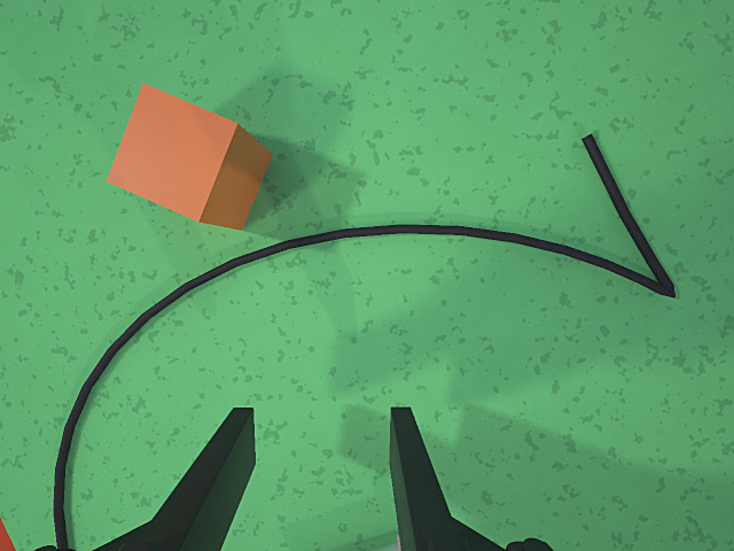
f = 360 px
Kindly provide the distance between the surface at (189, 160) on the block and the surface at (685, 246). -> ~168 mm
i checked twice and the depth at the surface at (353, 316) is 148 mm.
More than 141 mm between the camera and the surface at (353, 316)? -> Yep
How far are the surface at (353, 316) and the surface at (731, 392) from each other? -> ~149 mm
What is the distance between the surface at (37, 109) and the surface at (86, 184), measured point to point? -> ~38 mm
